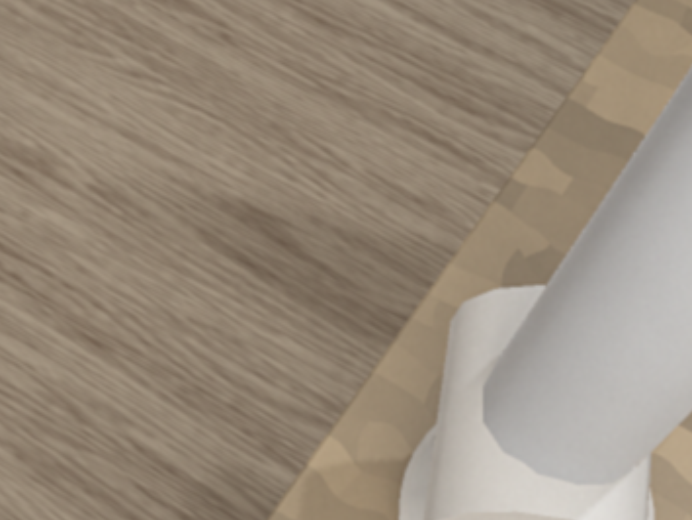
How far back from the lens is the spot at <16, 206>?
195 centimetres
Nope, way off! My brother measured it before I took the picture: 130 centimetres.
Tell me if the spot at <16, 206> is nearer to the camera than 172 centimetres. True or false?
True
